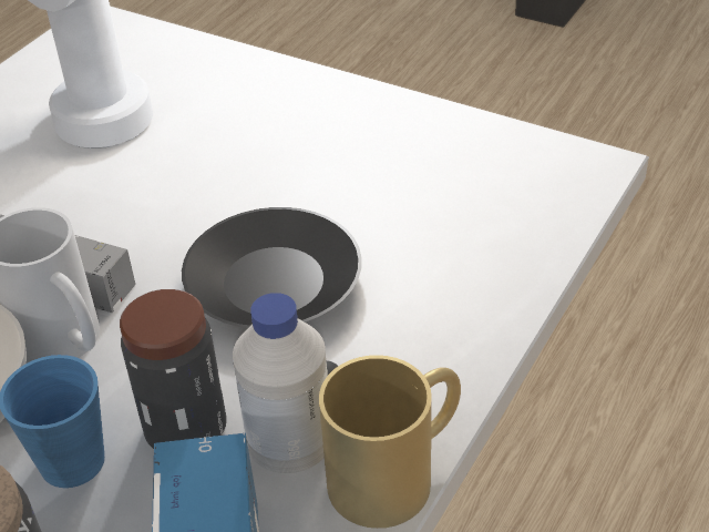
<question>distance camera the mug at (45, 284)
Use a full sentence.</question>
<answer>The mug at (45, 284) is at a depth of 83cm.</answer>
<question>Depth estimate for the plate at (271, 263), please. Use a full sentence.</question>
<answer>The plate at (271, 263) sits 96cm from the camera.</answer>
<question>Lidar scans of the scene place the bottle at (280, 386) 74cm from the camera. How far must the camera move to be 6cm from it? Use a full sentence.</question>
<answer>It works out to 68cm.</answer>
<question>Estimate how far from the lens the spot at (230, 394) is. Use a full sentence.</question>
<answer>The spot at (230, 394) has a depth from the camera of 86cm.</answer>
